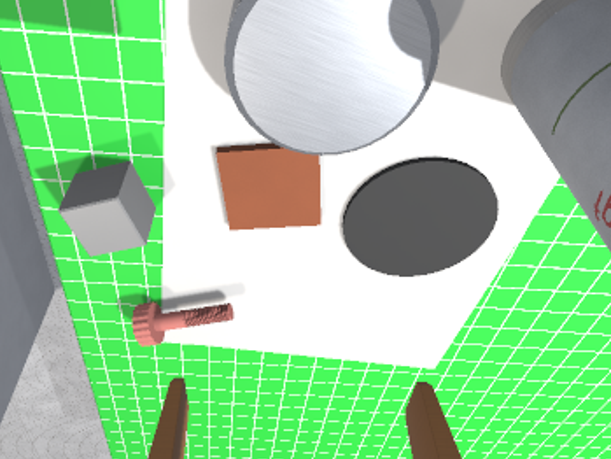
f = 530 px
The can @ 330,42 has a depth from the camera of 0.206 meters.
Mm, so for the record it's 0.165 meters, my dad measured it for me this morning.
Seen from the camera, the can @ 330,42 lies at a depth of 0.165 meters.
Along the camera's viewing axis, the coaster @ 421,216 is 0.245 meters out.
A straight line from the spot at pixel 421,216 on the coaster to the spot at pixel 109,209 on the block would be 0.136 meters long.
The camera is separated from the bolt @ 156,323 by 0.271 meters.
